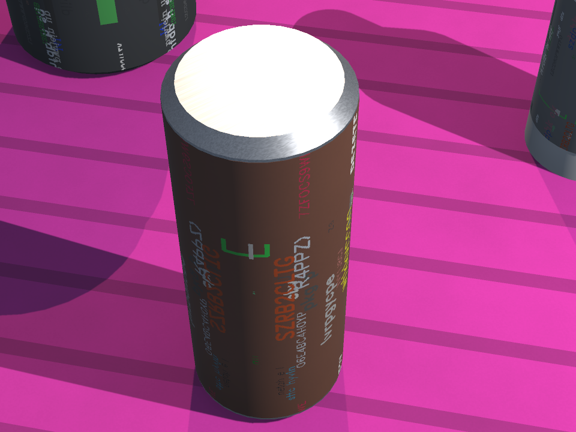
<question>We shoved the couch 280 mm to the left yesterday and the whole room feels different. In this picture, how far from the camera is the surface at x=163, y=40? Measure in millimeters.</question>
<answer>468 mm.</answer>
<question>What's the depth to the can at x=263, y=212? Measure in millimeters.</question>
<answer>268 mm.</answer>
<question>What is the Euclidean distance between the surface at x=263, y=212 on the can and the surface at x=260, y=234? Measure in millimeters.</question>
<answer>9 mm.</answer>
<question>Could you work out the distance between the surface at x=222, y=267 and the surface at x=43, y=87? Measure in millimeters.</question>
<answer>215 mm.</answer>
